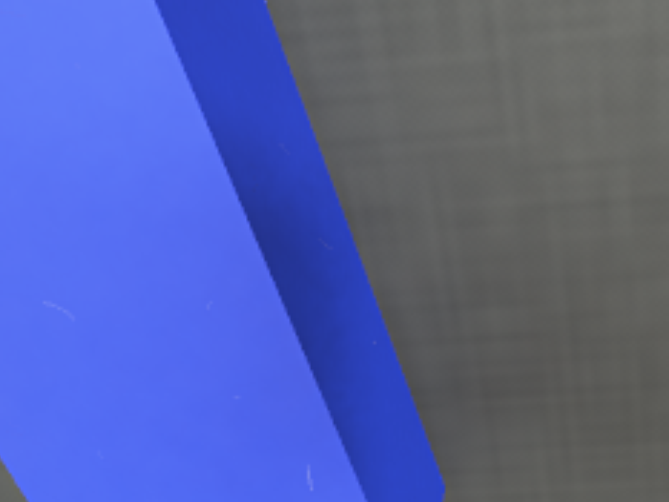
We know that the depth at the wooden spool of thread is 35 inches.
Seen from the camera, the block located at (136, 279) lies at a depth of 3.4 inches.
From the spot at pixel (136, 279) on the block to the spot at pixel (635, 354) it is 2 inches.
